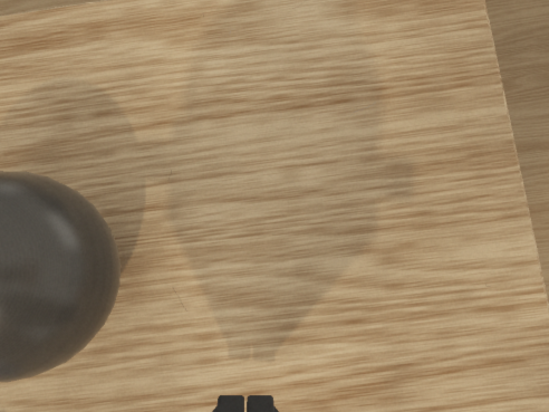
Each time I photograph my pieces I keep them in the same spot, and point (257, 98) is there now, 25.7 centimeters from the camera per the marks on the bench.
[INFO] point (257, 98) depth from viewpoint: 25.7 centimeters
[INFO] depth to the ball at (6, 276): 15.6 centimeters
